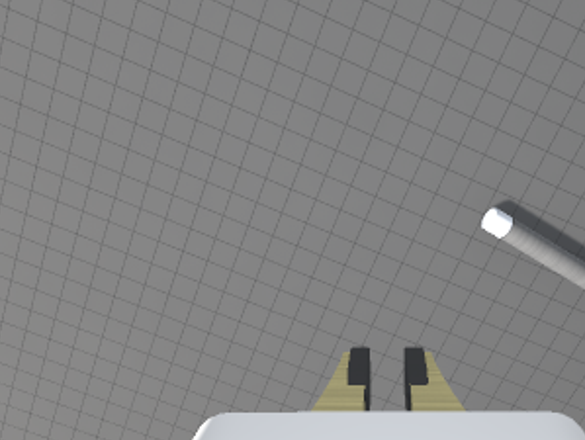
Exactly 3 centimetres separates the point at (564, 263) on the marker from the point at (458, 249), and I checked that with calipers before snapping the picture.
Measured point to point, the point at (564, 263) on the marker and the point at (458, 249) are 3 centimetres apart.
